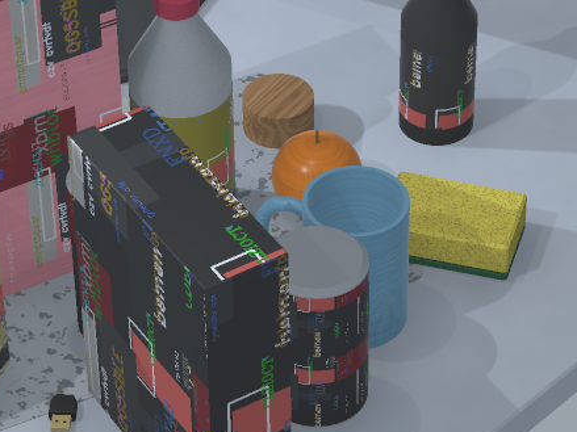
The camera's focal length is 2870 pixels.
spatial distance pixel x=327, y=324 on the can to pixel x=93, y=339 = 0.15 metres
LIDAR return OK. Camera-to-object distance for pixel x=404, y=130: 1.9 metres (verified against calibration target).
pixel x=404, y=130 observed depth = 1.9 metres
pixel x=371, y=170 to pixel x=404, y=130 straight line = 0.17 metres
